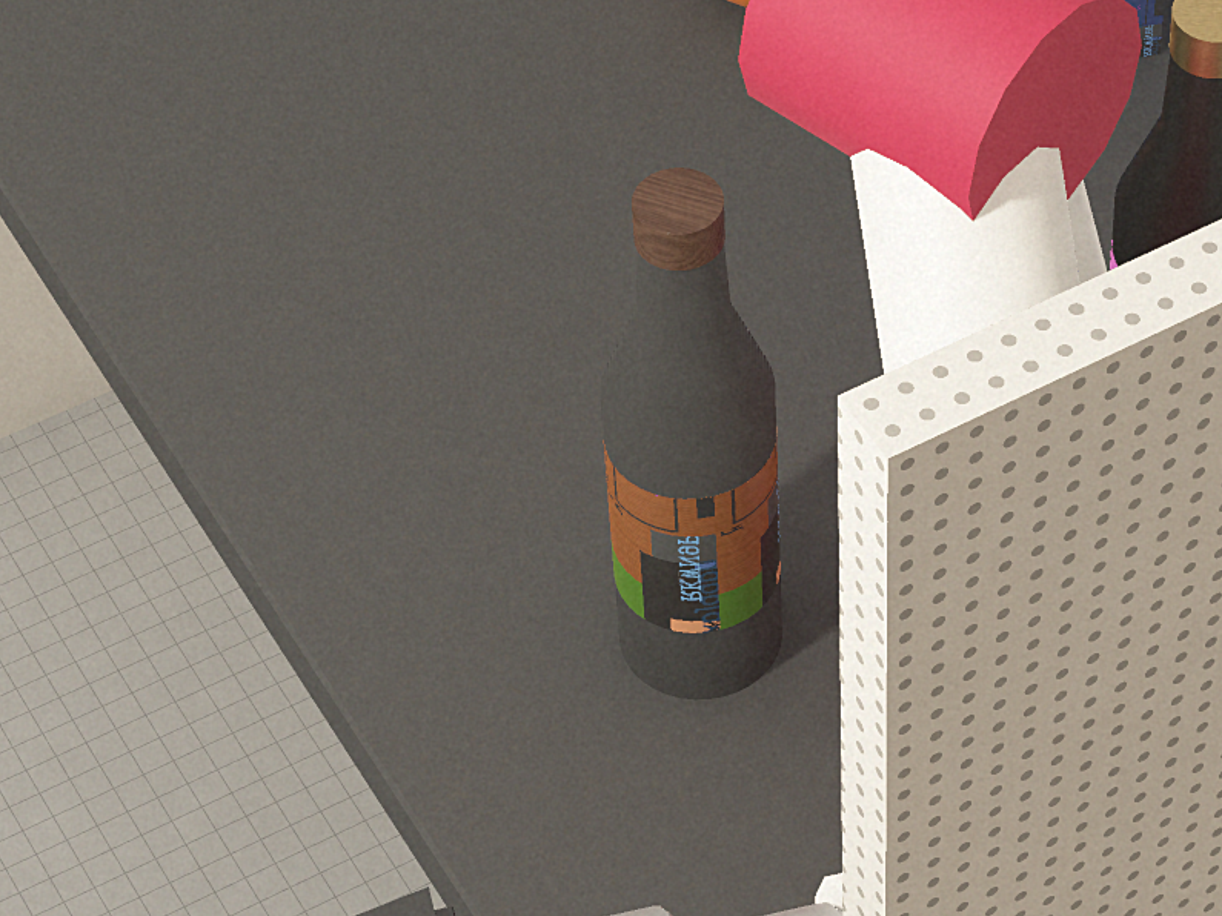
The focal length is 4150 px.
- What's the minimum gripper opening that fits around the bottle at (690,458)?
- Width-wise, the bottle at (690,458) comes in at 0.06m.
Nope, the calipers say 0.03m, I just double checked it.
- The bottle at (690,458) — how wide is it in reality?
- The width of the bottle at (690,458) is 0.03m.
